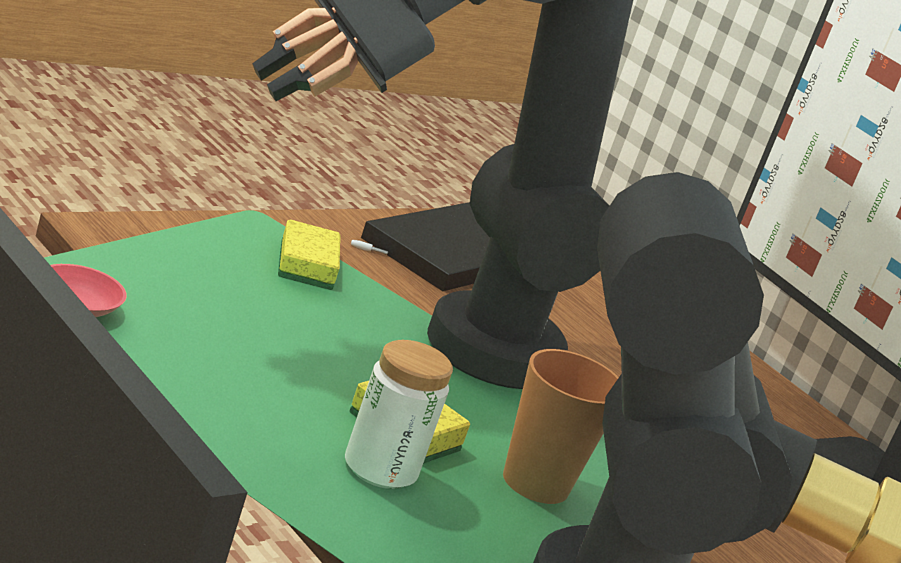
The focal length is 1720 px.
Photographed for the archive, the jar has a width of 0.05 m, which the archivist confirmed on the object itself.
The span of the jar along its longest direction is 0.1 m.
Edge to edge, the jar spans 0.05 m.
